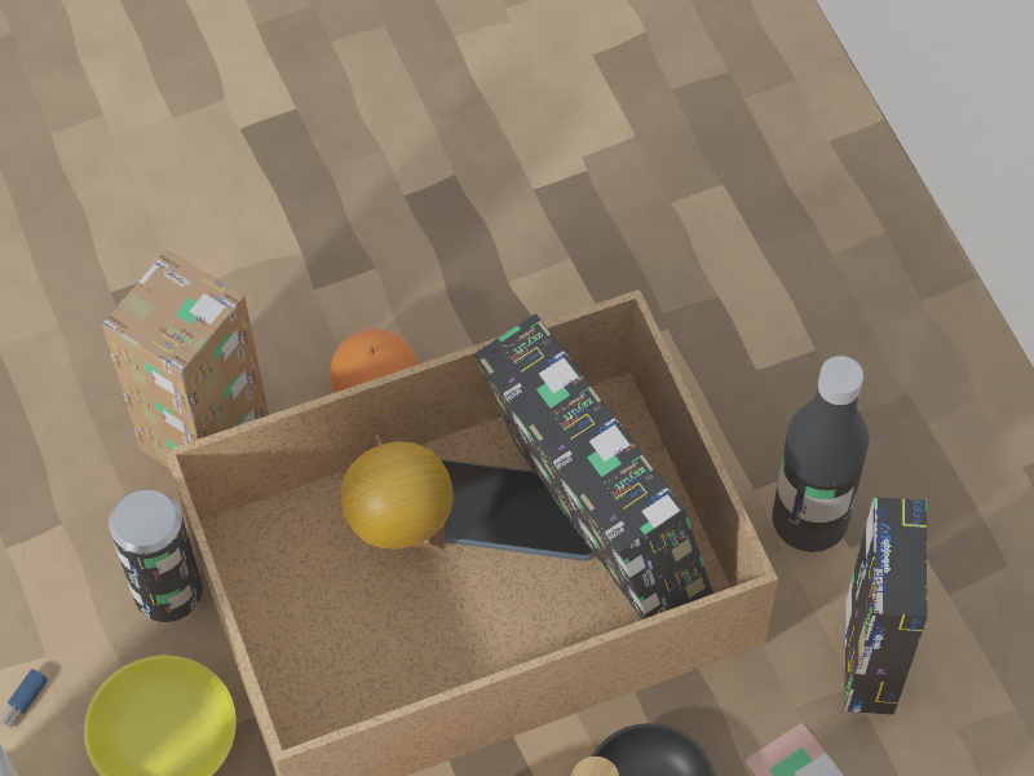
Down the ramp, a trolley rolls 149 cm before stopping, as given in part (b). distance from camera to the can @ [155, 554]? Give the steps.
Physical size ≈ 5.2 cm
Edge pixels: (121, 566), (190, 543)
Size in pixels = √((190 - 121)² + (566 - 543)²) = 73 px
Focal length ≈ 2520 px
Depth = focal length · physical size / size in pixels = 2520 · 5.2 / 73 = 179.5 cm
